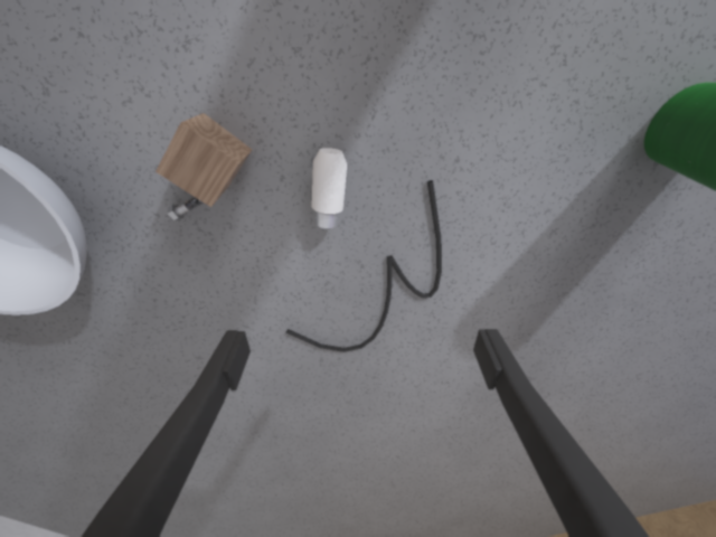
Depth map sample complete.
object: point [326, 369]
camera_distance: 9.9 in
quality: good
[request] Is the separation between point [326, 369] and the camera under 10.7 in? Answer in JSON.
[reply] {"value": true}
